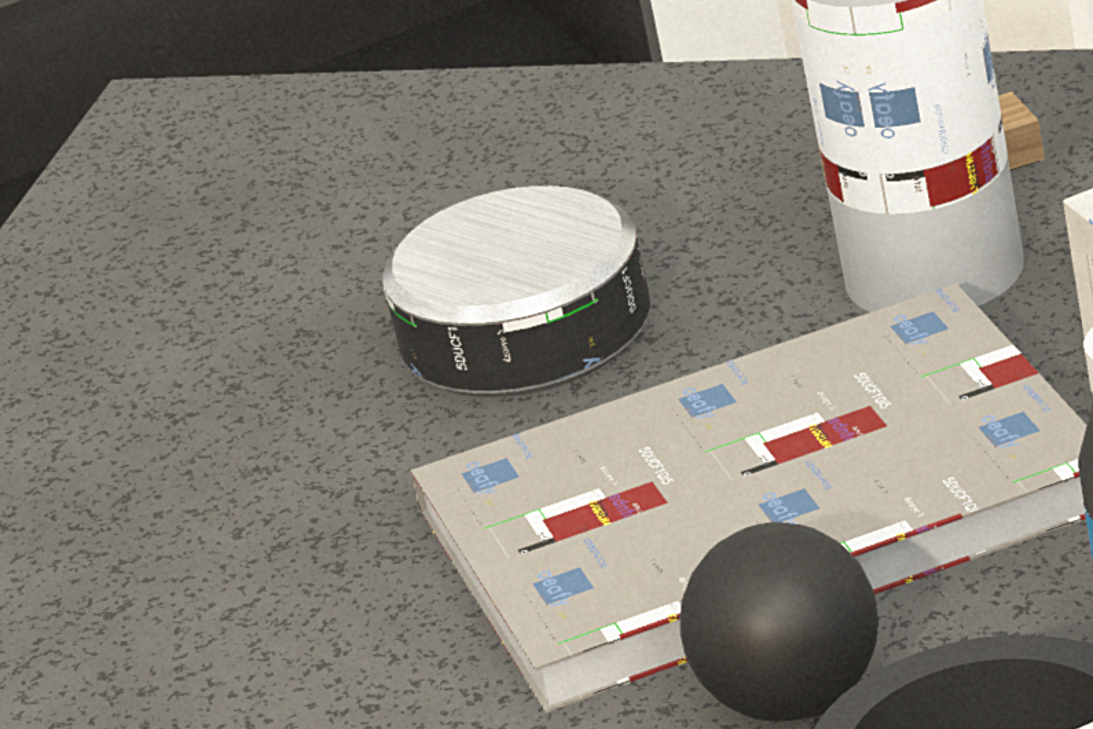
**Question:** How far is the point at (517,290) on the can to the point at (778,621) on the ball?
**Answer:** Approximately 0.24 meters.

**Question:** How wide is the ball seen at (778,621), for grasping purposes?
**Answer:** The ball seen at (778,621): about 0.06 meters.

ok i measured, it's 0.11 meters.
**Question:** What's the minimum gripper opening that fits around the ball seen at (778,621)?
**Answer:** 0.11 meters wide.

